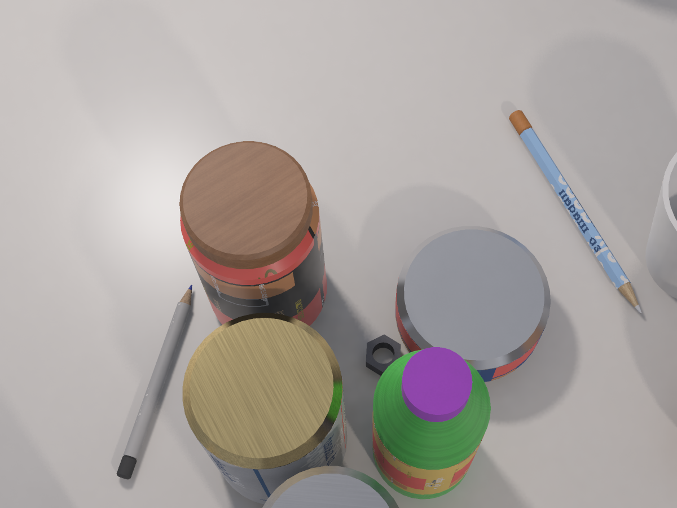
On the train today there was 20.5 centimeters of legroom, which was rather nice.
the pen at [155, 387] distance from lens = 57.2 centimeters
